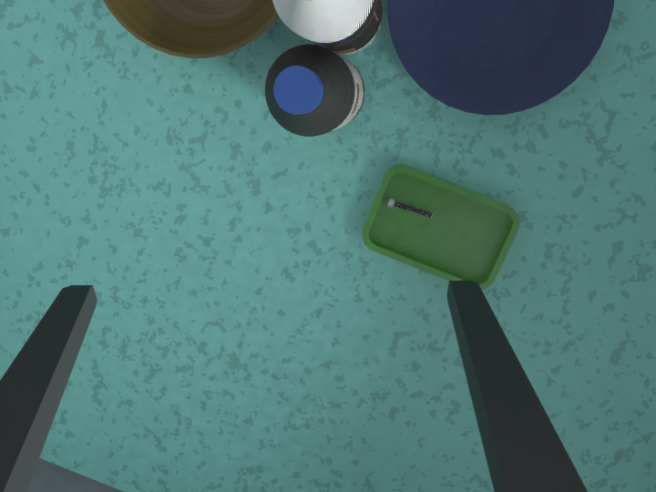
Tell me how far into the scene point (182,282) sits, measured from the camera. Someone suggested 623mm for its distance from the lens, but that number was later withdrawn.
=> 592mm
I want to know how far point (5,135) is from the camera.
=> 581mm
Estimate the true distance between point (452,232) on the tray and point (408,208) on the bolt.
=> 45mm
